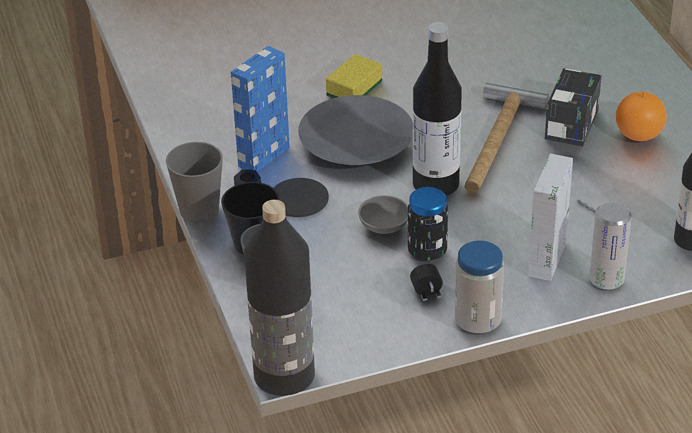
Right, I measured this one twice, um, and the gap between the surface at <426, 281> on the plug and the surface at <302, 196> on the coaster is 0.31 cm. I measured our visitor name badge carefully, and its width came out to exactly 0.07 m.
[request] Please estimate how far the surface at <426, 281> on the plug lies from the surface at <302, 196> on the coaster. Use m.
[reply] 0.31 cm can't be right. It looks like about 0.31 m.
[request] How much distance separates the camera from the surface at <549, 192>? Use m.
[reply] 2.52 m
